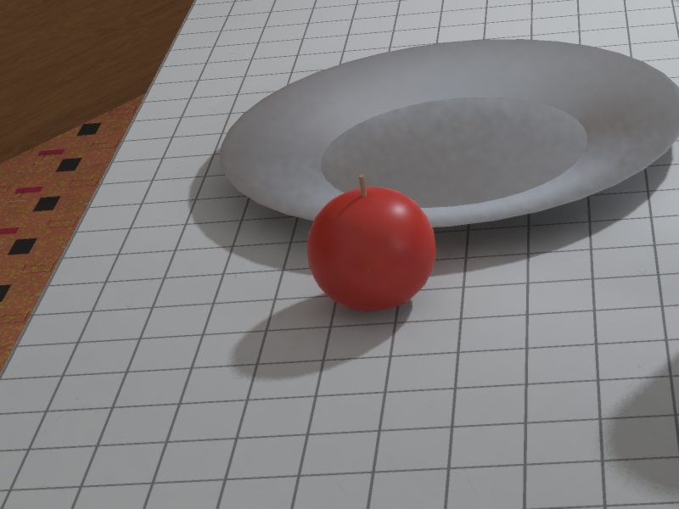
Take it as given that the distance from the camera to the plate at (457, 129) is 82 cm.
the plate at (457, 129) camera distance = 82 cm.
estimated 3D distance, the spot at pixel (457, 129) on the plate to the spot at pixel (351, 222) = 18 cm.
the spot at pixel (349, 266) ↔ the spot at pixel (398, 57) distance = 25 cm.
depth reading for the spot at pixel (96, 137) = 260 cm.
